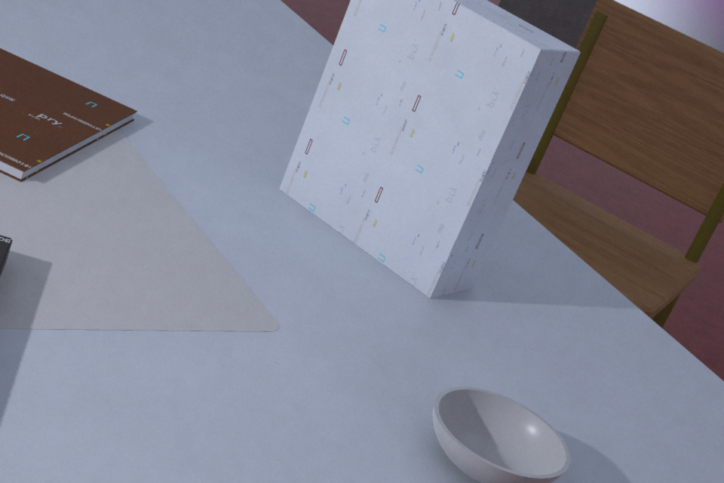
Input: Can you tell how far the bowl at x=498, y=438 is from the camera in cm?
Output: around 80.2 cm
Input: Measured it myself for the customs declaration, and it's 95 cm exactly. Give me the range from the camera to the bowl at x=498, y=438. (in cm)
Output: 95 cm
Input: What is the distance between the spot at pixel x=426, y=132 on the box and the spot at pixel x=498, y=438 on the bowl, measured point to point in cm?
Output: around 31 cm
